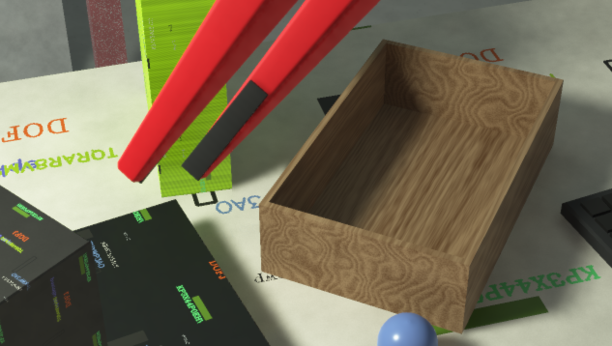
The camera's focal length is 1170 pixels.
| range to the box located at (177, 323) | 774 millimetres |
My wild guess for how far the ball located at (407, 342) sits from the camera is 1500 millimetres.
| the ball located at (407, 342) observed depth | 754 millimetres |
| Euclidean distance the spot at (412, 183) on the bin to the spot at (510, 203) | 103 millimetres |
